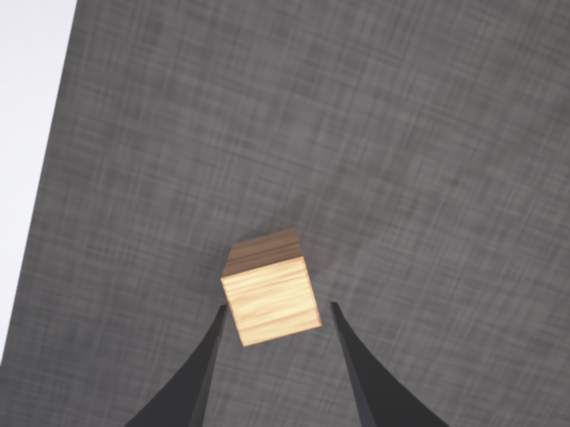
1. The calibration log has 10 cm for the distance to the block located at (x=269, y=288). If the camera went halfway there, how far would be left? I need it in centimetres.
5 cm
